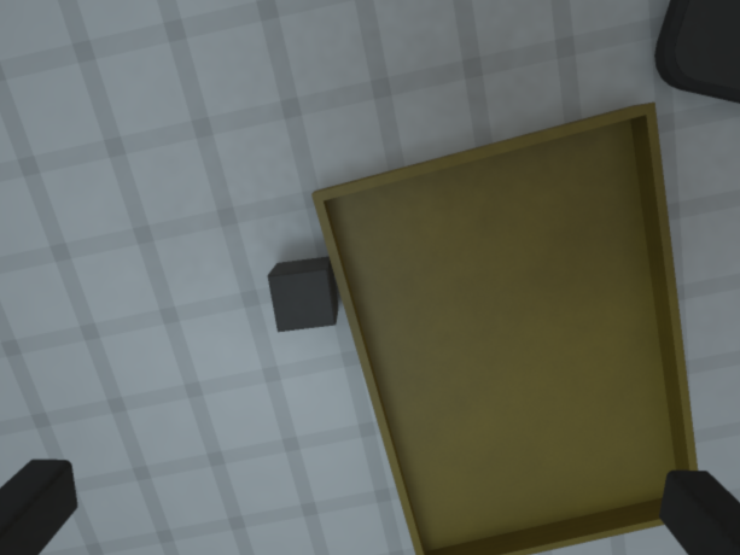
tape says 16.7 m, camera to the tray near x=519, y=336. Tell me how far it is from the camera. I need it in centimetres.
About 16.7 centimeters, going by the photo. Is 16.7 m a typo?
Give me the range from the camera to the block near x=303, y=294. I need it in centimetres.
Approx. 14.8 centimeters.
